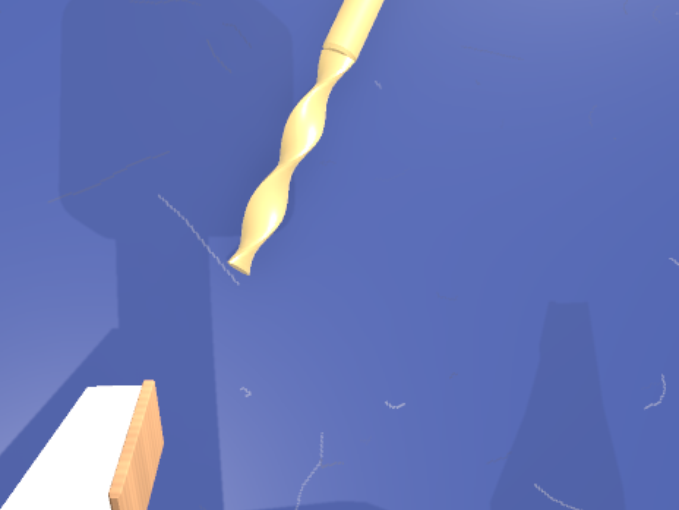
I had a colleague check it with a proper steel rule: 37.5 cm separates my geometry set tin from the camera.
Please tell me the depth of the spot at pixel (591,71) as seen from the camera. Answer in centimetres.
17
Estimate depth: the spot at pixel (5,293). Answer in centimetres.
14.1
